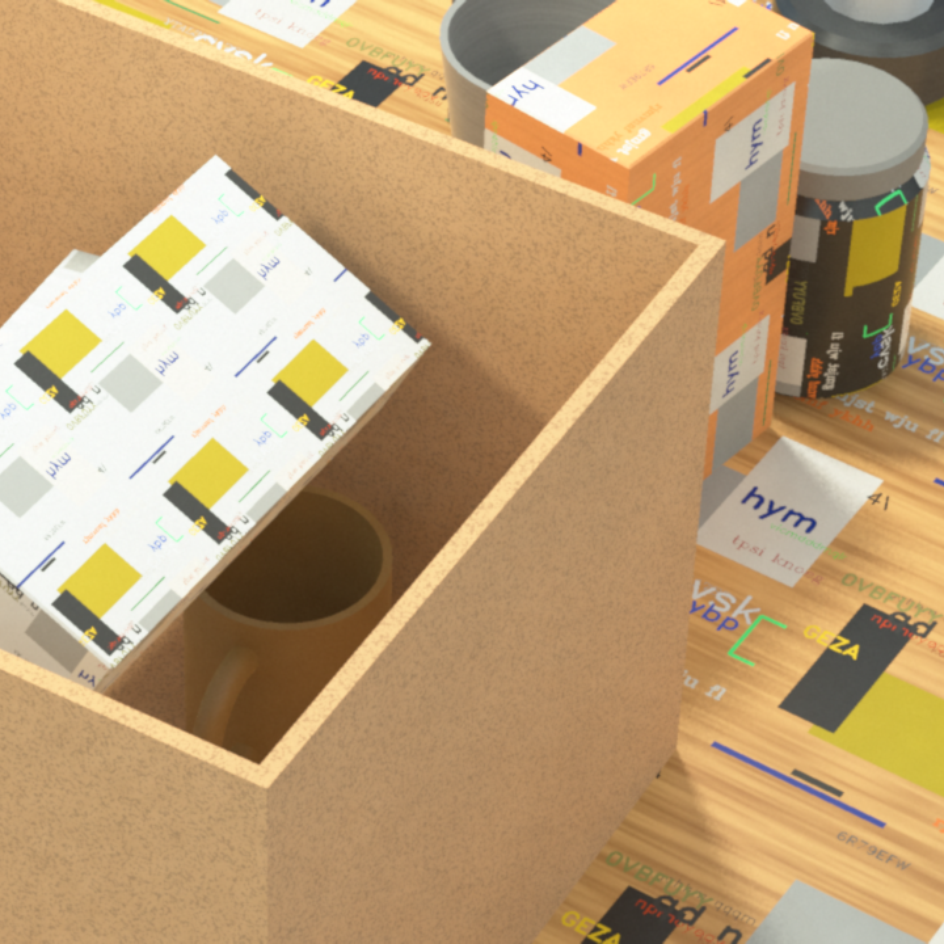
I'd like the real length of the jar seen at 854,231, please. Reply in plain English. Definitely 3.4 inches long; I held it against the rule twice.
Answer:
3.4 inches.
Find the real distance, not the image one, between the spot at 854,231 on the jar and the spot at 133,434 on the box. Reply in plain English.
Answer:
I get 10 inches.
